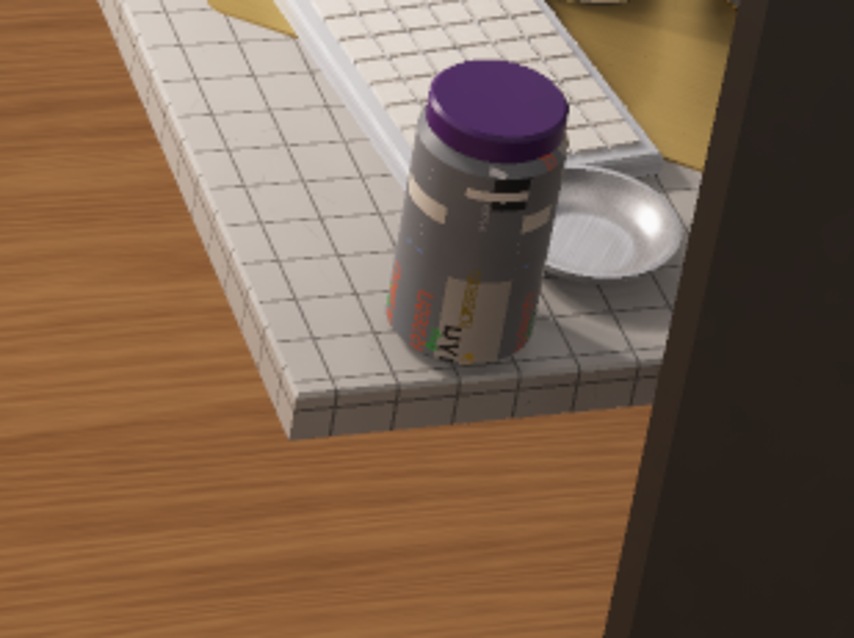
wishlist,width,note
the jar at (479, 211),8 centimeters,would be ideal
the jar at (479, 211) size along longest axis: 14 centimeters
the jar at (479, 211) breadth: 7 centimeters
